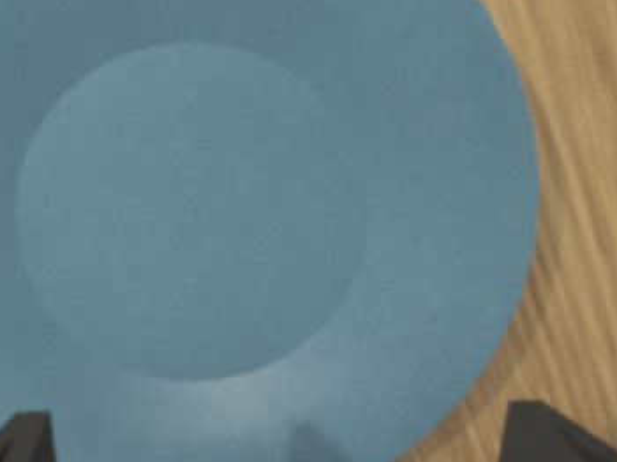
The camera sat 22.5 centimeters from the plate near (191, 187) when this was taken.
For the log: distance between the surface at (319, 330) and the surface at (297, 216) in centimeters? 4.3
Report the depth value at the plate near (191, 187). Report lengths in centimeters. 22.5
